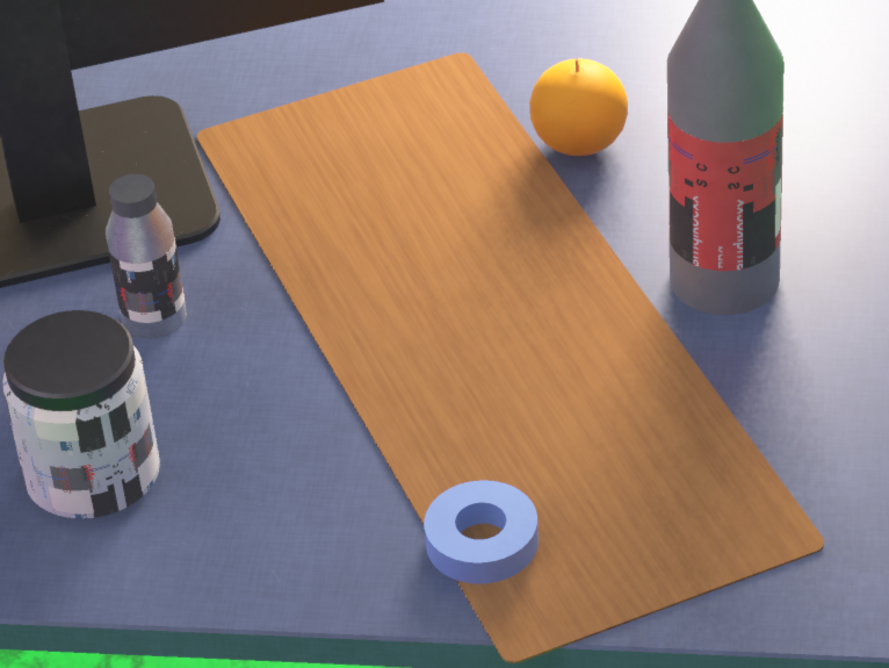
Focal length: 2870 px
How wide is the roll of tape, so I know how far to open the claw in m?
0.07 m

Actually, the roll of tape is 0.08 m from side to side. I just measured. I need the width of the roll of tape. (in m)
0.08 m

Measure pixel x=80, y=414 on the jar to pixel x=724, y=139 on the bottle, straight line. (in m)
0.51 m

